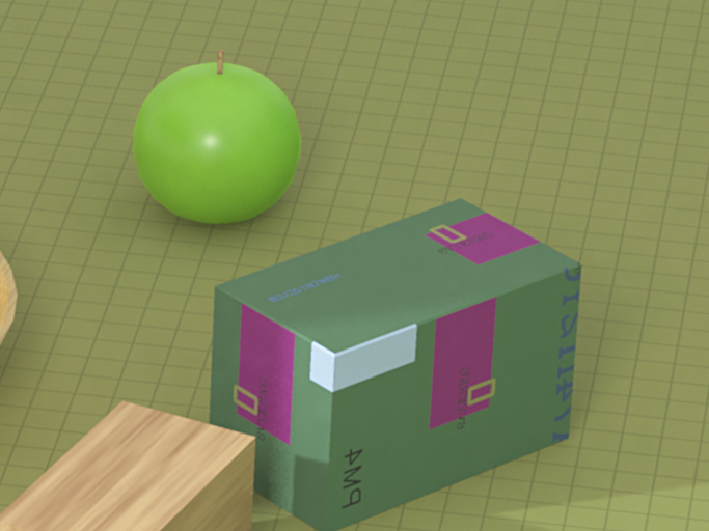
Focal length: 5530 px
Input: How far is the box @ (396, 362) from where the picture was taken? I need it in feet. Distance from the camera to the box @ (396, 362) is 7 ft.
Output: 7 ft
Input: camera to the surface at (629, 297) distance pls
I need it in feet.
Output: 8 ft
